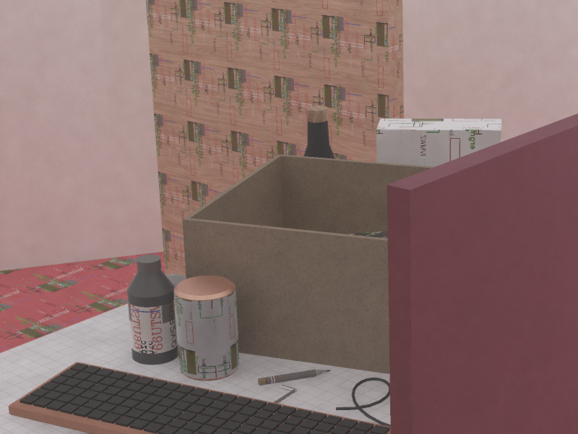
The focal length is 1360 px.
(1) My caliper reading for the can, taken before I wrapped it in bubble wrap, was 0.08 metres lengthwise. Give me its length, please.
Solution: 0.08 metres
